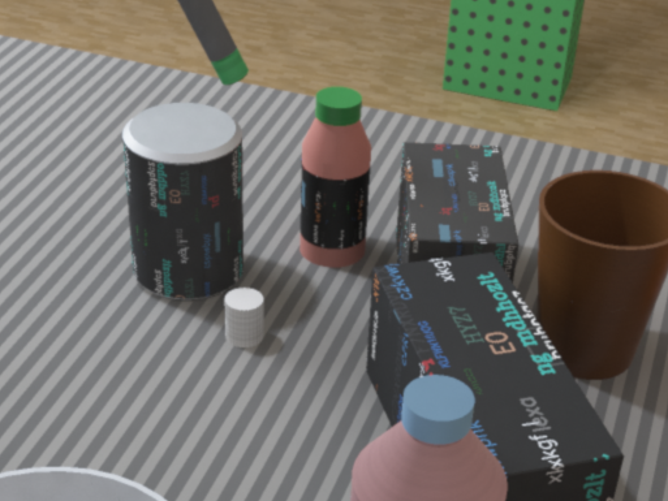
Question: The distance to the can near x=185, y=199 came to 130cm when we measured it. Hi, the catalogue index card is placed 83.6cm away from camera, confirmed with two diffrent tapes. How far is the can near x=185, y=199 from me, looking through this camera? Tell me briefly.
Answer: Depth: 130cm.

